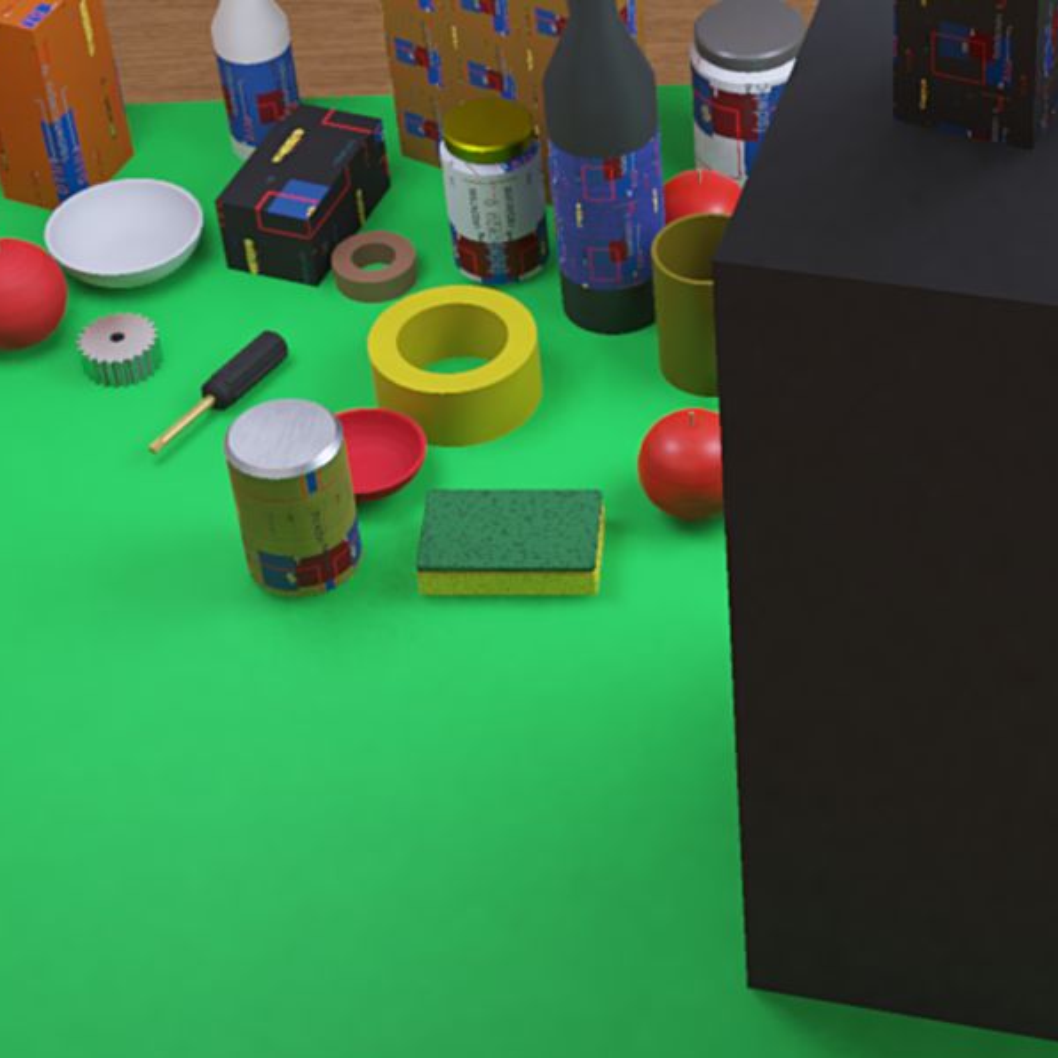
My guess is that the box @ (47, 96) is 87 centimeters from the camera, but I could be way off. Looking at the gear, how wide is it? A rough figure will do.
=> Approximately 5 centimeters.
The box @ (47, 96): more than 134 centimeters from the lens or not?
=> yes
